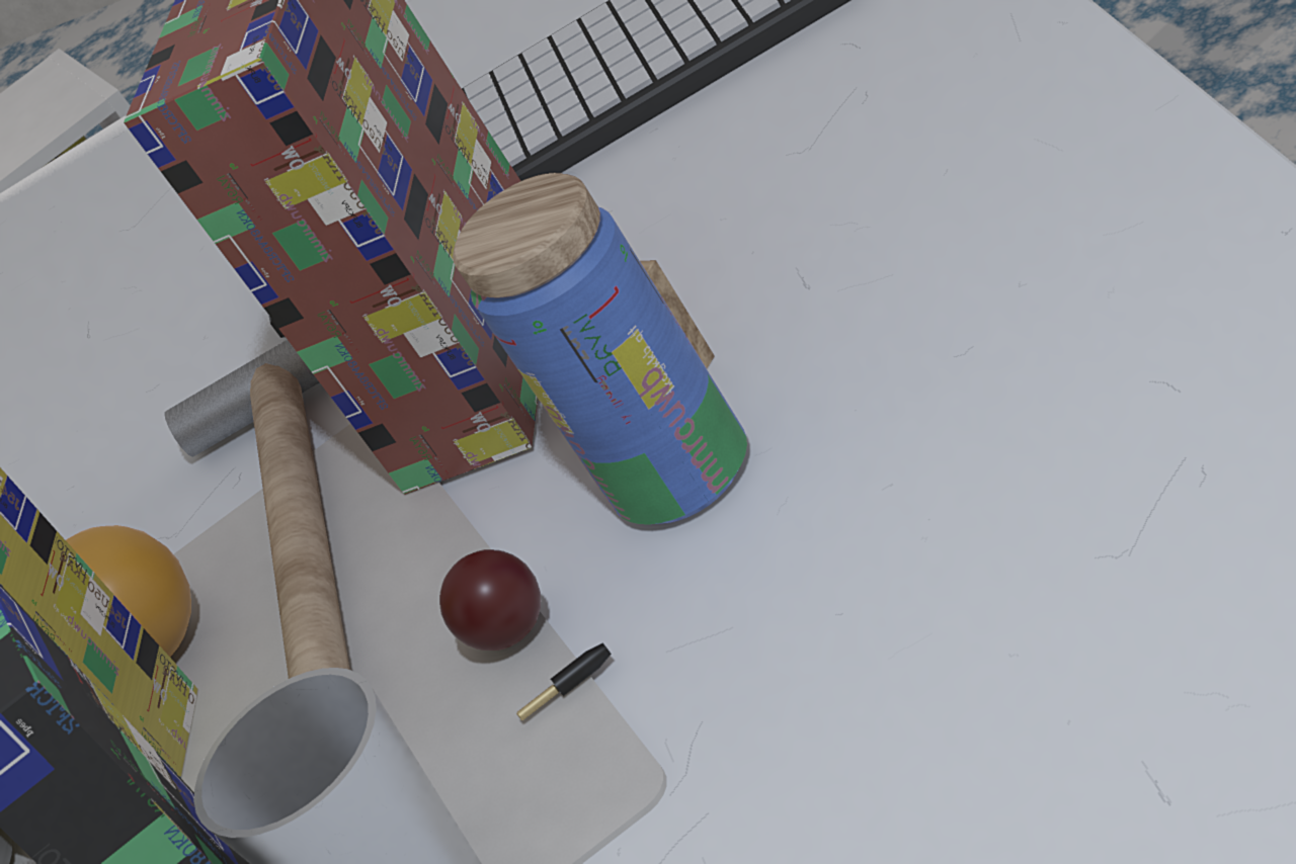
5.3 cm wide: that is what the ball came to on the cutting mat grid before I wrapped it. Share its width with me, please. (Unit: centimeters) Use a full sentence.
The width across the ball works out to 5.3 cm.
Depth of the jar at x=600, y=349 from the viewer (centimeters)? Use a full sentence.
Along the camera's viewing axis, the jar at x=600, y=349 is 115.4 cm out.
